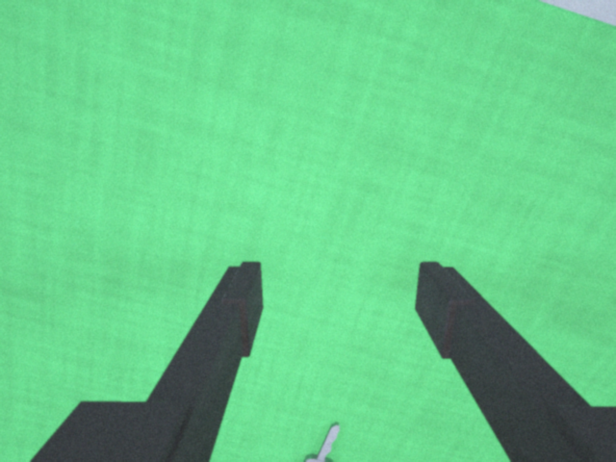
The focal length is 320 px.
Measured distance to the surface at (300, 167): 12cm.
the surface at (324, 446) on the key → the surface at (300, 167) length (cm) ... 13.6
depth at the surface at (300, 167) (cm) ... 12
